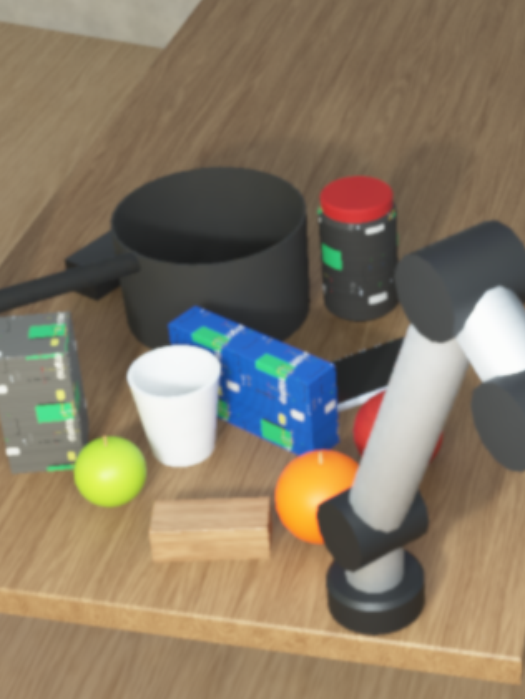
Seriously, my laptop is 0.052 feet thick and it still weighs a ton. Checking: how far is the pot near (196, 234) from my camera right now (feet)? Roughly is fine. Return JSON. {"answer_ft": 6}
